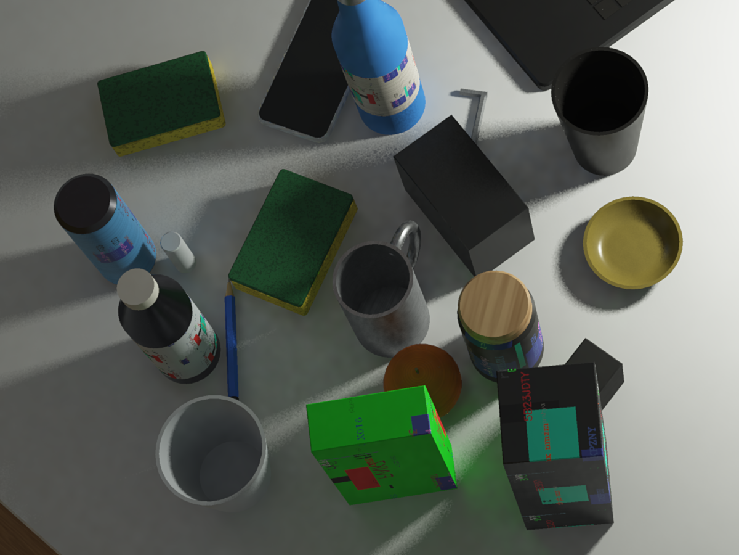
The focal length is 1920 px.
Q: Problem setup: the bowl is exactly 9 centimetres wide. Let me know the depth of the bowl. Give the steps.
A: Real size = 9.0 cm (as stated)
Edge pixels: (583, 242), (682, 242)
Size in the image = 682 − 583 = 99 px
Depth = focal length × real size / size in the image = 1920 × 9.0 / 99 = 174.5 cm
